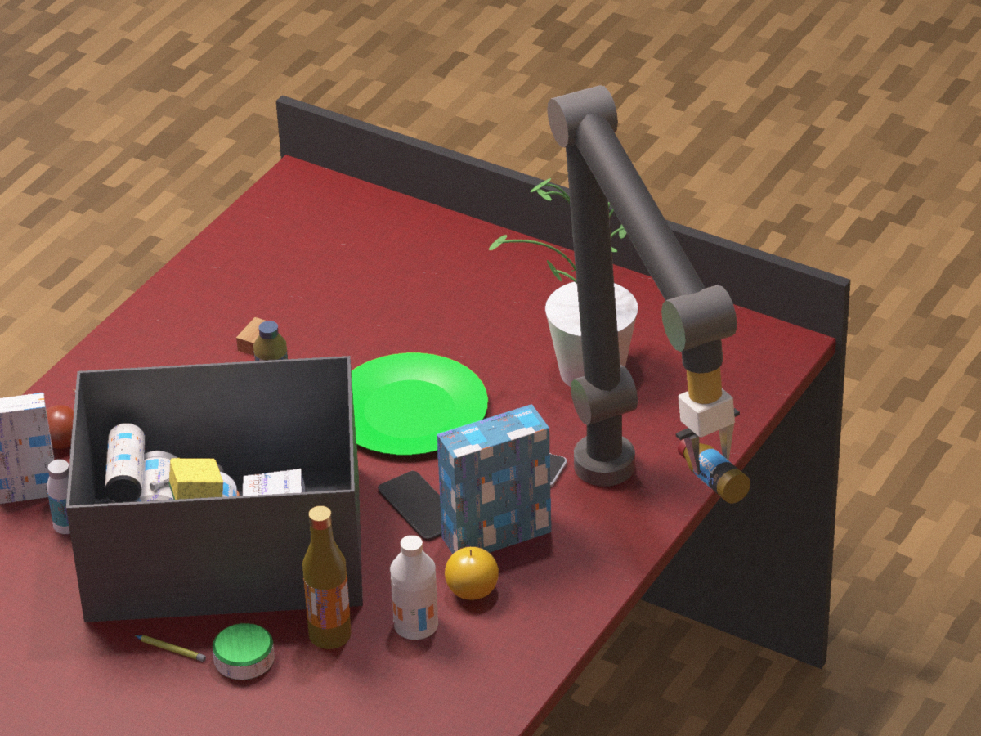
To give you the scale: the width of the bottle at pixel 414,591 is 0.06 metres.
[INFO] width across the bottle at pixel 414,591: 0.06 metres
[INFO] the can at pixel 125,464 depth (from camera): 4.15 metres
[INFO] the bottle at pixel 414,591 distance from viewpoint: 4.01 metres
